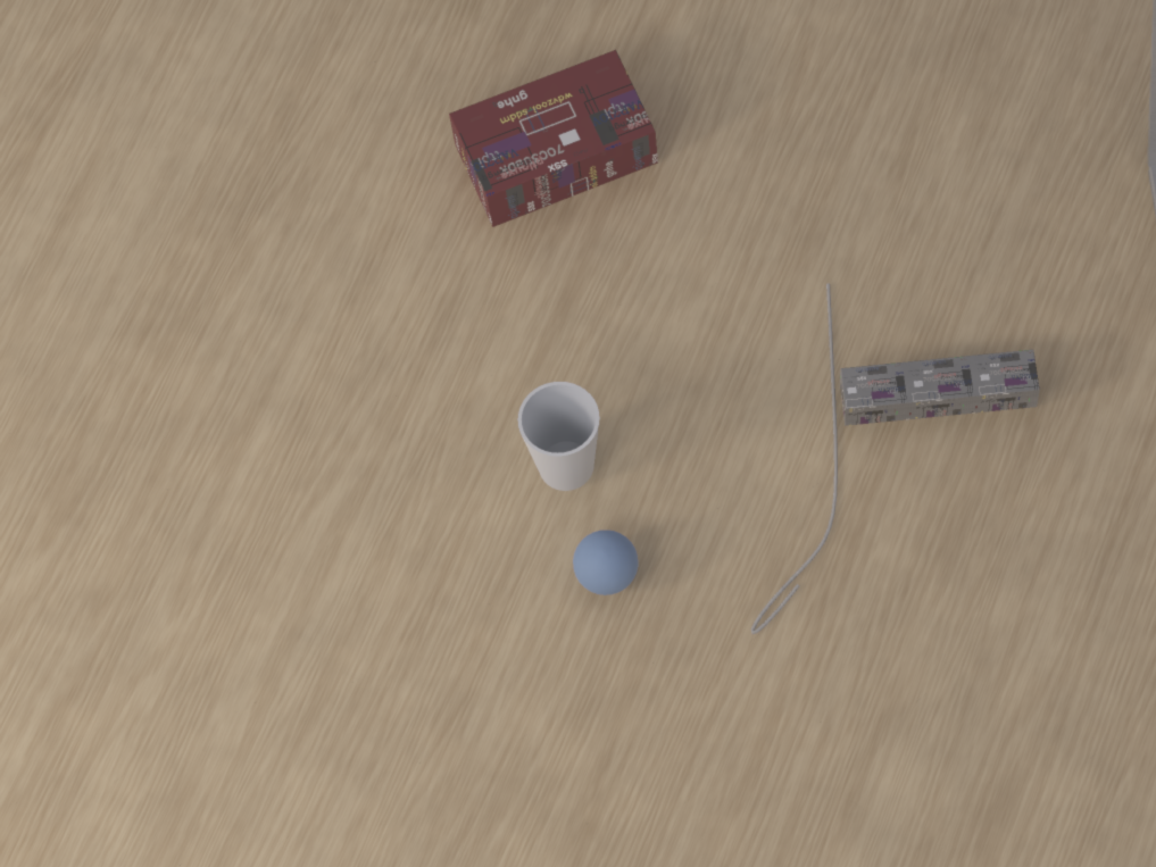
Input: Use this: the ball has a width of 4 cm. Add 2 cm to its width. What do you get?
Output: It works out to 6 cm.
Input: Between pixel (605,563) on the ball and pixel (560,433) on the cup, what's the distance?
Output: I get 11 cm.
